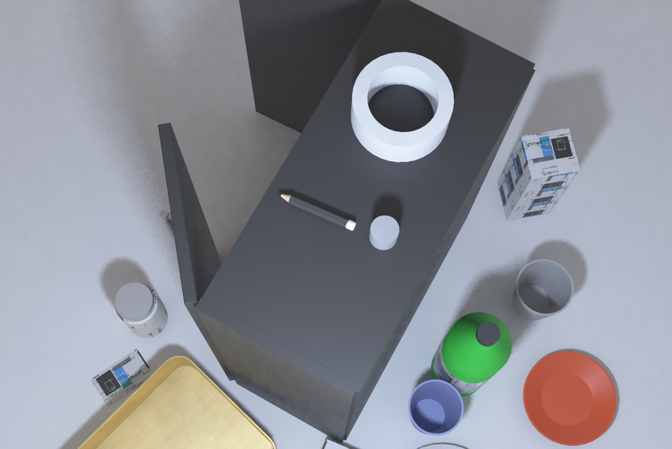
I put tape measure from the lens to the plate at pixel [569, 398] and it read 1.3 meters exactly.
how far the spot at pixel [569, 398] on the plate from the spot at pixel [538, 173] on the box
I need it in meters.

0.294

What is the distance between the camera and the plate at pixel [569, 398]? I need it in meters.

1.3

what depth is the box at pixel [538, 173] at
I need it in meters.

1.206

